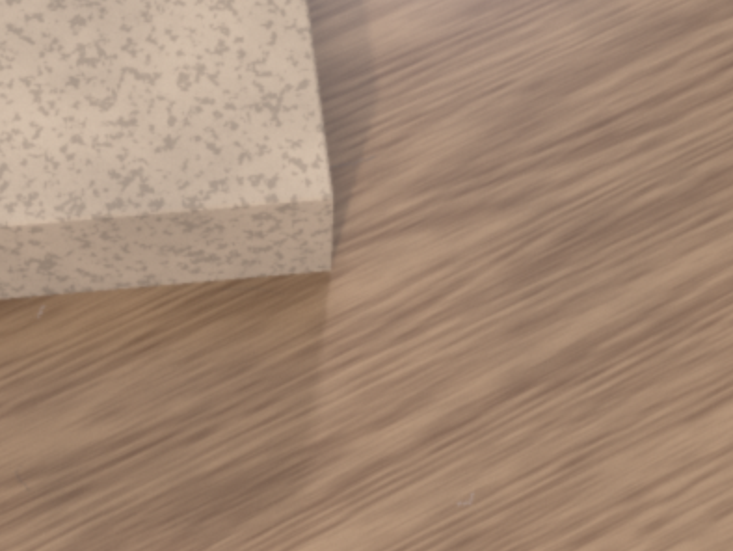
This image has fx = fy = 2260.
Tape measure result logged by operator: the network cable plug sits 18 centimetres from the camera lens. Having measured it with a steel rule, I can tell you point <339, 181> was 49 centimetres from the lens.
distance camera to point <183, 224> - 45.5 centimetres.
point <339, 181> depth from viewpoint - 49 centimetres.
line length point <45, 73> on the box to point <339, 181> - 6.9 centimetres.
